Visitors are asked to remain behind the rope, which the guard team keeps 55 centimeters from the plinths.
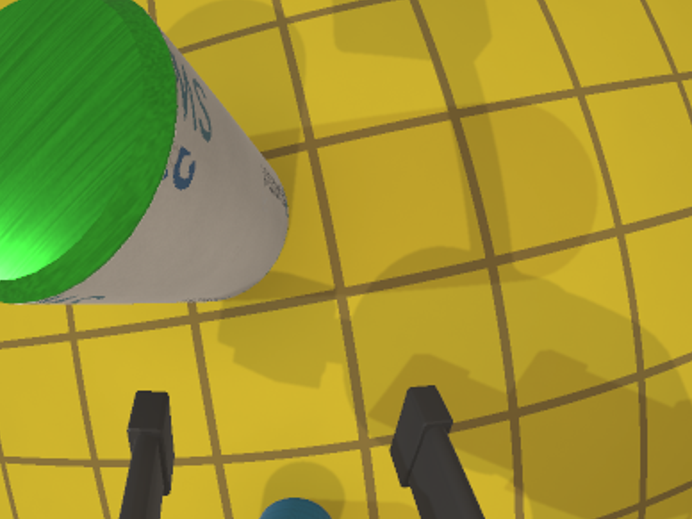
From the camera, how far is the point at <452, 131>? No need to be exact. Estimated at 19 centimeters.
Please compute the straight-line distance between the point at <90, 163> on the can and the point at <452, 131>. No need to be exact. 15 centimeters or so.
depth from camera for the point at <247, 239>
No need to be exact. Estimated at 13 centimeters.
